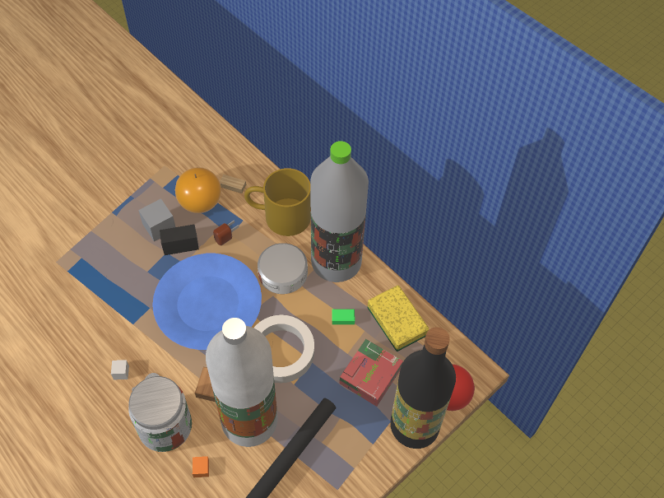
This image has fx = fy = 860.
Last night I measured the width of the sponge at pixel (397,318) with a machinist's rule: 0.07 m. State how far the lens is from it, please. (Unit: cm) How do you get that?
Physical span = 7.0 cm, as given
Edge pixels: (381, 328), (413, 307)
Span in pixels = sqrt((413 - 381)^2 + (328 - 307)^2) = 38 px
Depth = focal length * physical span / span in pixels = 860 * 7.0 / 38 = 158.4 cm
